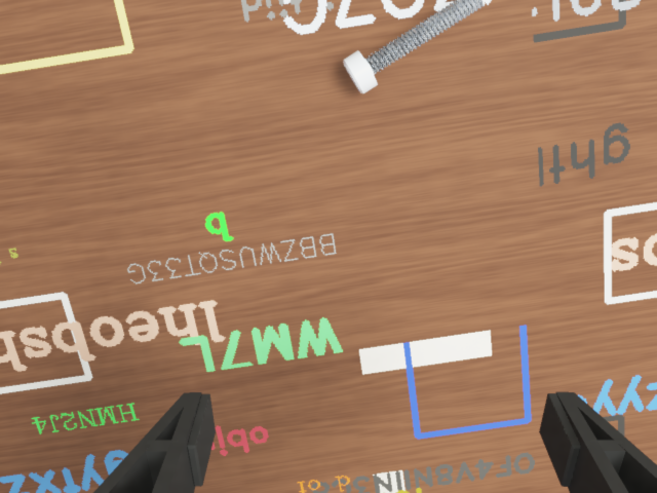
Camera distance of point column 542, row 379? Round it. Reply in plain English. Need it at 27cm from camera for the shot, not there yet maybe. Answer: Around 28cm.
